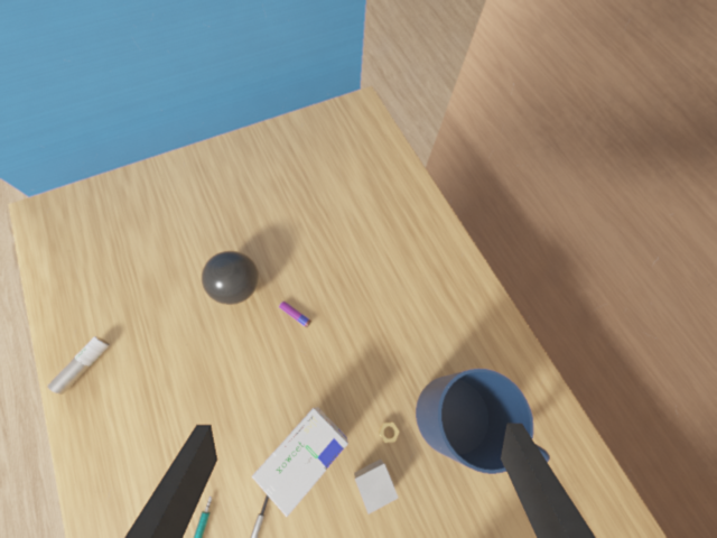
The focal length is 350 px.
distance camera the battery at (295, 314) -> ~42.6 cm.
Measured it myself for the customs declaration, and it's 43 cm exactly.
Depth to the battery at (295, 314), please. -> 43 cm.
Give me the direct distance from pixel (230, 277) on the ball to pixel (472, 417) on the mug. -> ~32 cm.
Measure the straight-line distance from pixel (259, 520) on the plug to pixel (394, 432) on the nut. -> ~16.4 cm.
